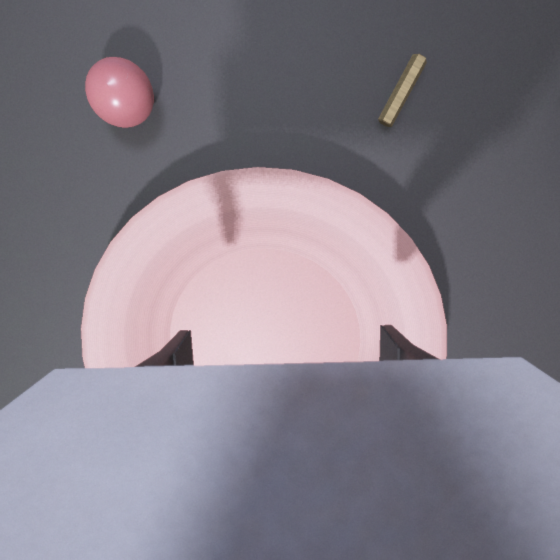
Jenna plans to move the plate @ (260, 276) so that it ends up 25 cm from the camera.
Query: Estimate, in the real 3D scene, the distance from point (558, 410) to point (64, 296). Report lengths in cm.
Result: 24.6
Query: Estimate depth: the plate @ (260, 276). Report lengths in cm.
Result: 22.2
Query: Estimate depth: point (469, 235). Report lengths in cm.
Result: 21.9
